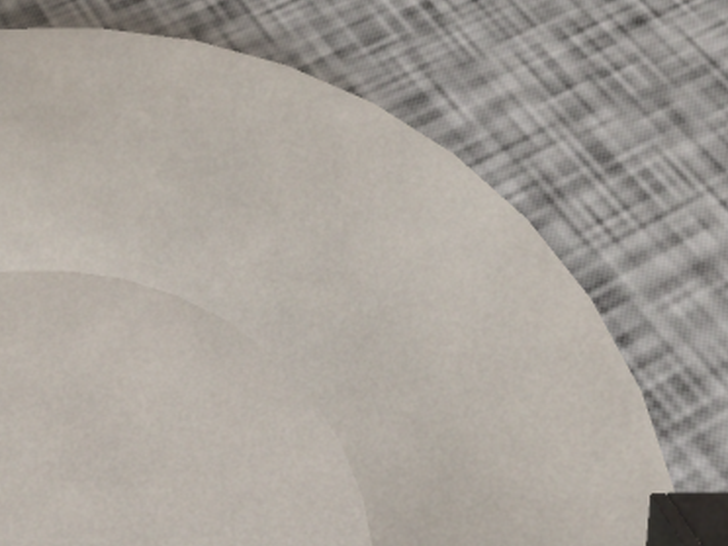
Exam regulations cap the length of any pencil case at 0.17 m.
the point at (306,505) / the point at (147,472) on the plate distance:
0.028 m
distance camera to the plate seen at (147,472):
0.217 m
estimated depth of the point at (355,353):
0.226 m
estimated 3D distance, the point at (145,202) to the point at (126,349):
0.03 m
